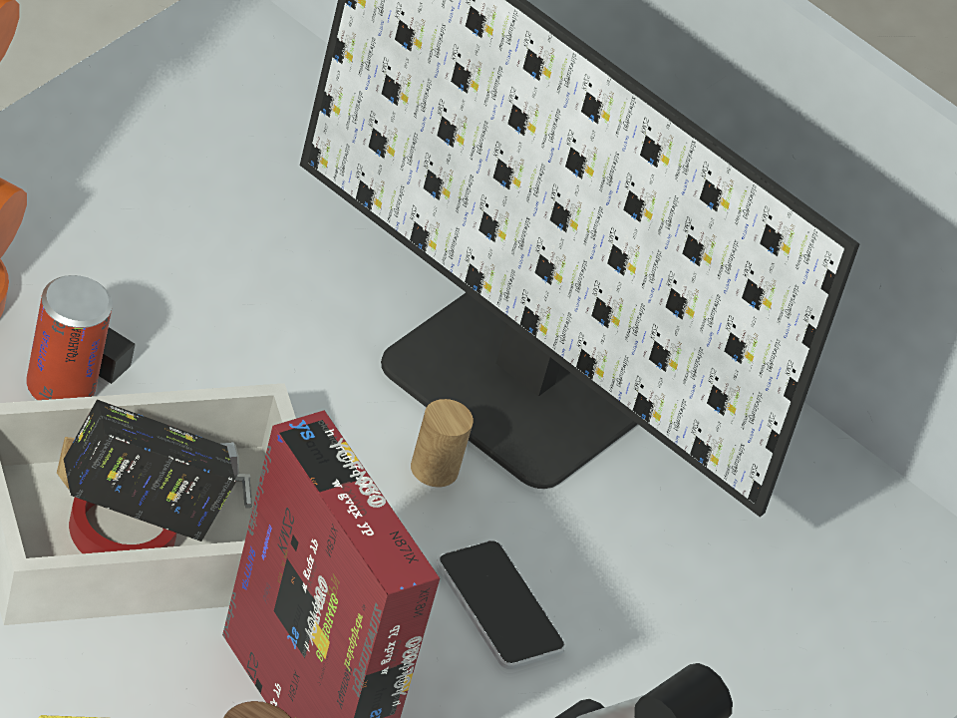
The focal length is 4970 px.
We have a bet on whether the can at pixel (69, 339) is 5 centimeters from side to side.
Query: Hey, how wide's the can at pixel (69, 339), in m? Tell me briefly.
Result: Maybe 0.06 metres.
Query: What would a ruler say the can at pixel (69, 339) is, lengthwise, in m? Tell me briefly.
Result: Roughly 0.12 metres.
